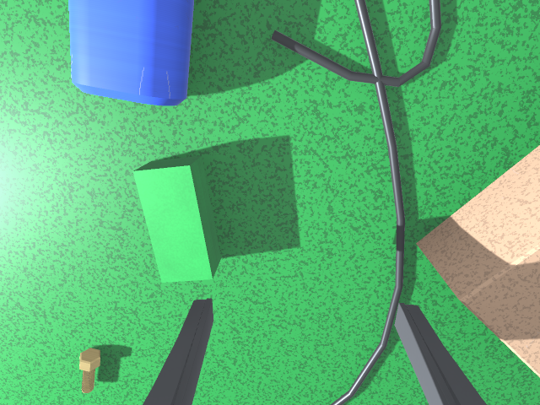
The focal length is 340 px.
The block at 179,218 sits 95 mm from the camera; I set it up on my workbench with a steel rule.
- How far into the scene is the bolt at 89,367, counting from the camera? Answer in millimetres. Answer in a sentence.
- The range from the camera to the bolt at 89,367 is 125 mm.
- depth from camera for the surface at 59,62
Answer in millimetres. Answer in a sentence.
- The camera sees the surface at 59,62 at a depth of 95 mm.
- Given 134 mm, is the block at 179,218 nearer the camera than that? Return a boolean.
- True
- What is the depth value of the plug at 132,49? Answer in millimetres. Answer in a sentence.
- Seen from the camera, the plug at 132,49 lies at a depth of 75 mm.
